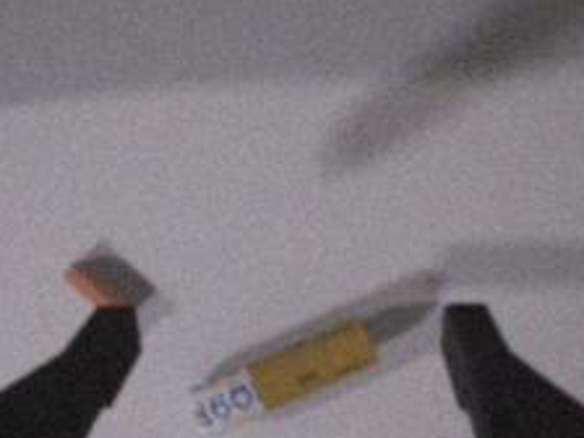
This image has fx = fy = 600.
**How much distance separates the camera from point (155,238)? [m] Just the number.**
0.159

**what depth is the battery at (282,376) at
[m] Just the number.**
0.149

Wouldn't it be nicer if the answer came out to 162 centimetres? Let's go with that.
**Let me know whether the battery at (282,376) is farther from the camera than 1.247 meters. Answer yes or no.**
no

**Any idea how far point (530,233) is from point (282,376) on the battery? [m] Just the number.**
0.082

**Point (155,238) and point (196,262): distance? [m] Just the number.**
0.013

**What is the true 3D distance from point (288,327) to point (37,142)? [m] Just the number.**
0.086

